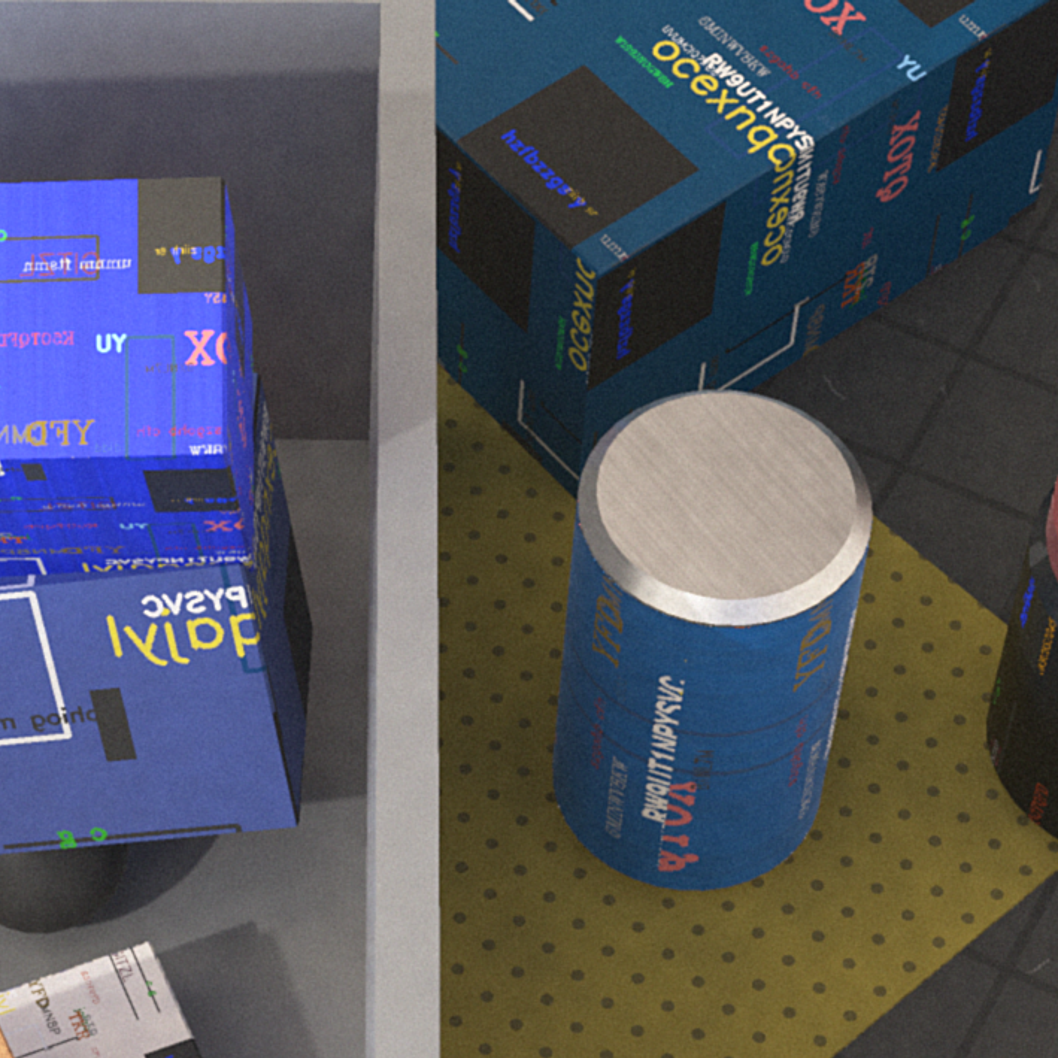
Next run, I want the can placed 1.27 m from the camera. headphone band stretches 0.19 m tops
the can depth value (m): 0.94
